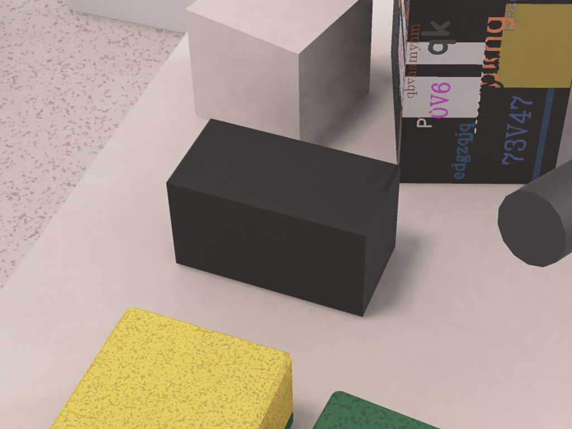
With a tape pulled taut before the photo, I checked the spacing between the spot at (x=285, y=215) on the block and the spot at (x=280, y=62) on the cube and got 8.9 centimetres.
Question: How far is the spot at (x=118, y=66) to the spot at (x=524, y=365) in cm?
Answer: 175.7 centimetres

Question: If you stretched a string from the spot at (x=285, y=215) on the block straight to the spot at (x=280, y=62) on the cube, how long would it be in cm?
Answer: 8.9 centimetres

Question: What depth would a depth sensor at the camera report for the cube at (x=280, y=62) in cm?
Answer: 50.3 centimetres

